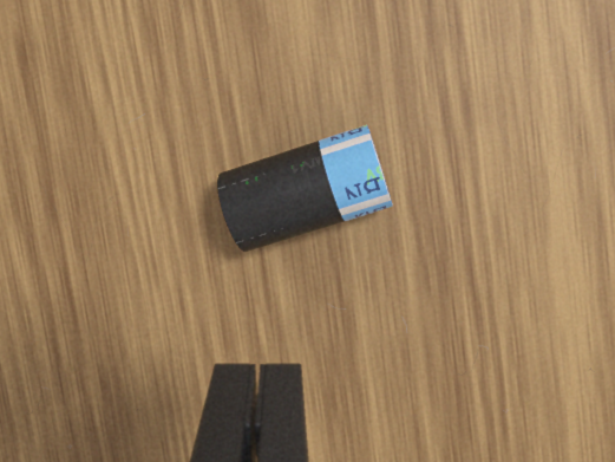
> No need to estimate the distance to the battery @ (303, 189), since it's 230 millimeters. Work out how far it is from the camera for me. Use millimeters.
230 millimeters
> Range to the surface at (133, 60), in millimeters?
263 millimeters
